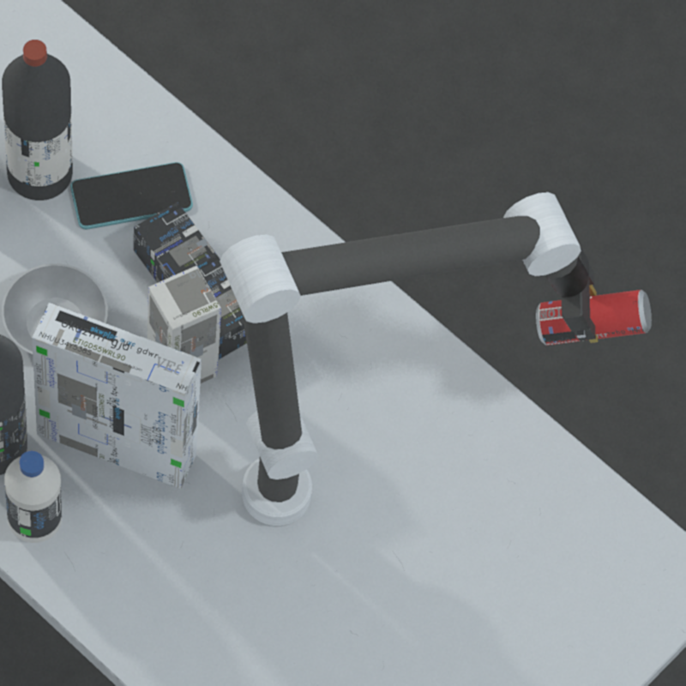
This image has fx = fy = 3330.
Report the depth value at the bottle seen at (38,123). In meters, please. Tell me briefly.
Somewhere near 4.24 m.
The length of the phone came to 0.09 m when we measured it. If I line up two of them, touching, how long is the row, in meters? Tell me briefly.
That would be 0.18 m.
